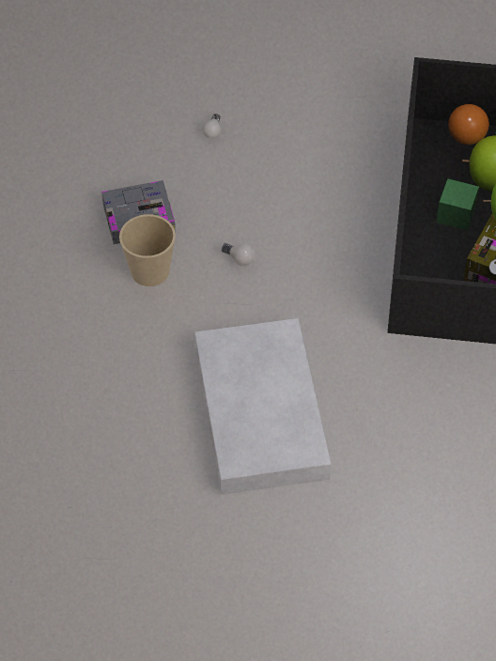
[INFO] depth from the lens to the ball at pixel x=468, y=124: 2.3 m
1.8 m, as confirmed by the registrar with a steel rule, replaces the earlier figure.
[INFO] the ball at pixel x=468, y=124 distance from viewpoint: 1.8 m
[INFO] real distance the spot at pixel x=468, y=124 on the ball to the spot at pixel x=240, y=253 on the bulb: 0.29 m
